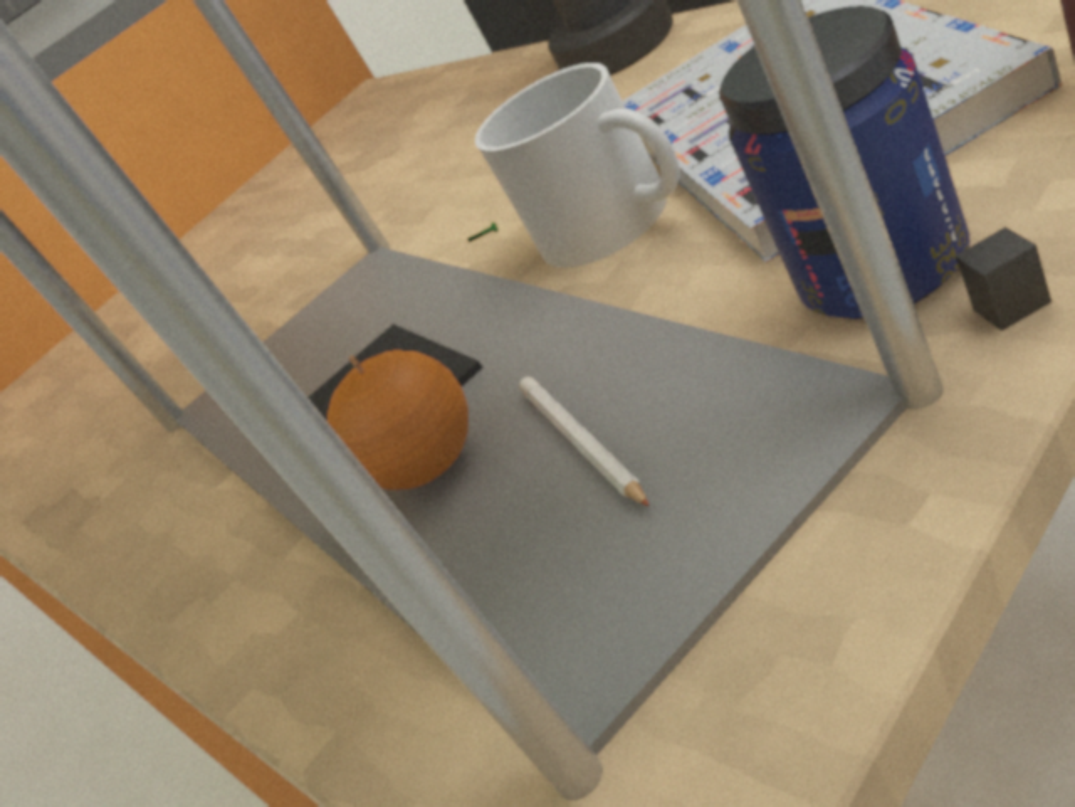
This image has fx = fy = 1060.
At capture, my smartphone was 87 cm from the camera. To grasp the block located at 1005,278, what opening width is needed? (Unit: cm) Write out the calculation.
Depth ~ 40.0 cm
Edges: (970, 297), (1038, 258)
Size in the image = sqrt((1038 - 970)**2 + (297 - 258)**2) = 78 px
True size = depth * size in the image / focal length = 40.0 * 78 / 1060 = 2.9 cm
